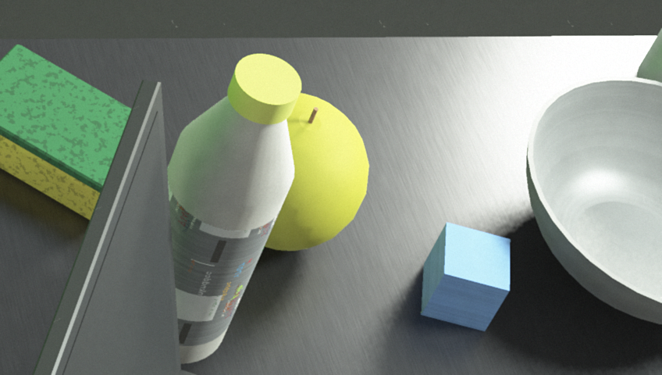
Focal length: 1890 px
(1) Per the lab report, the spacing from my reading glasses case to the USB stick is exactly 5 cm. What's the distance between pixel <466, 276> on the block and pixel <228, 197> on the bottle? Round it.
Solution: 18 cm
